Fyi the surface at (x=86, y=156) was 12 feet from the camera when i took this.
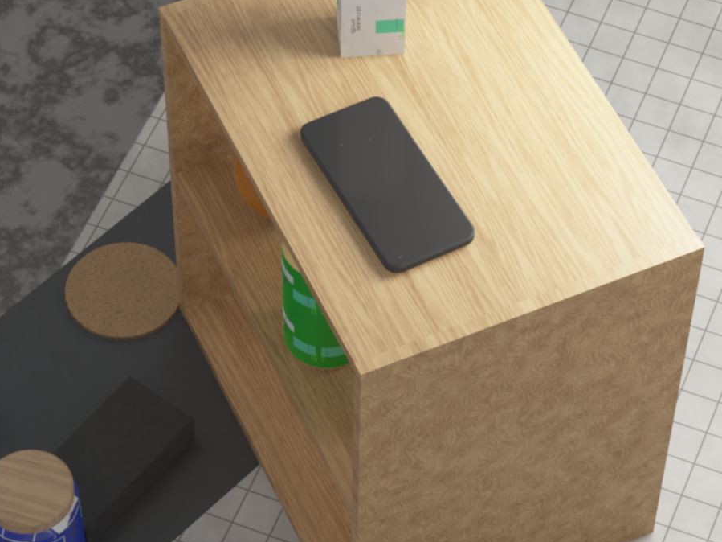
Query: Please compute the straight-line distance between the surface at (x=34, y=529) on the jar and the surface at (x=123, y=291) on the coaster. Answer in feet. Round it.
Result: 1 foot
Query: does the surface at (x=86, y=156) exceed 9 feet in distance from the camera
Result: yes
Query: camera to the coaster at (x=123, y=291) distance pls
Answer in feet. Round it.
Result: It's 8 feet away.
